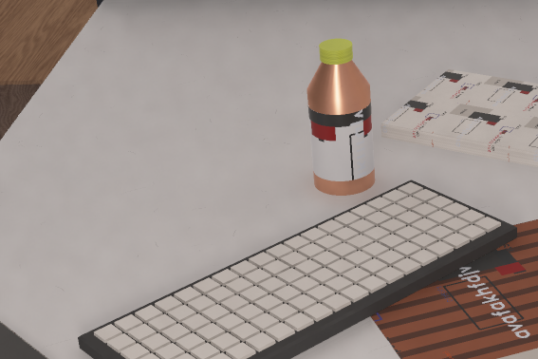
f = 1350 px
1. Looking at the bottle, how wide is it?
Something like 5.6 centimeters.
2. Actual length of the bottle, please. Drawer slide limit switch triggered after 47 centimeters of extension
Maybe 14.5 centimeters.
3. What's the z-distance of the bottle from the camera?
Somewhere near 121.9 centimeters.
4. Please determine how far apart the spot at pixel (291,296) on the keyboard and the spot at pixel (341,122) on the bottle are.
About 21.2 centimeters, straight-line.
